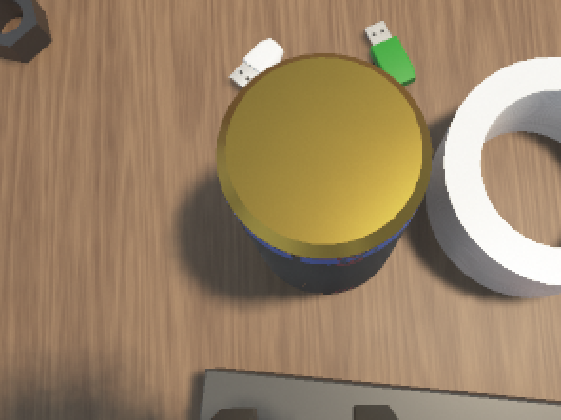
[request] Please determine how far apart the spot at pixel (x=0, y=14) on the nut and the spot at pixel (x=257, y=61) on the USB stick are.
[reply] 14.2 cm.
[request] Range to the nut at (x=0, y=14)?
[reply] 33.4 cm.
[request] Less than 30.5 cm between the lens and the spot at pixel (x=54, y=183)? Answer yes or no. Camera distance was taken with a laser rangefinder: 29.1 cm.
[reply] Yes.
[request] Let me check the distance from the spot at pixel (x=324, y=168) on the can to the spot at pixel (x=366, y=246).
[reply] 2.7 cm.
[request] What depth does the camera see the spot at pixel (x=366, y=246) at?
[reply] 16.8 cm.
